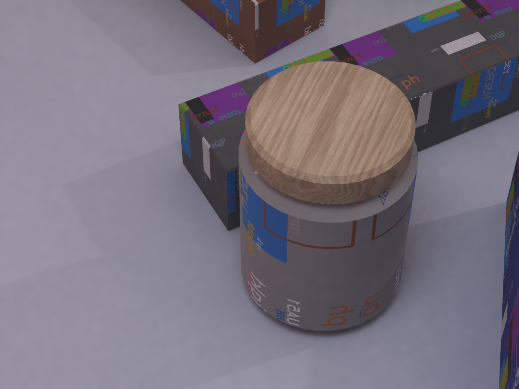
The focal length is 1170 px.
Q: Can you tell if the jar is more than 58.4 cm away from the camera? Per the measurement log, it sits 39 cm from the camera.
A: No.
